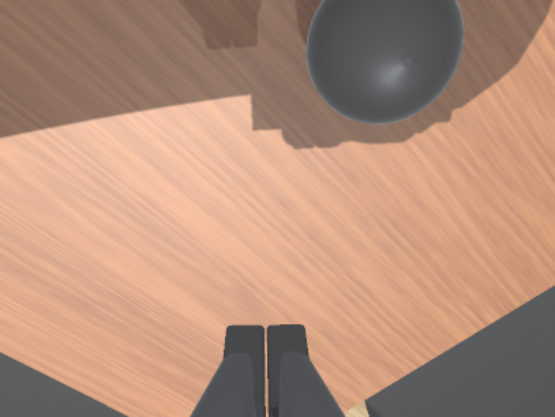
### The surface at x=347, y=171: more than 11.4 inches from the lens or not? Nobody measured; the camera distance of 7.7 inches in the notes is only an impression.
No.

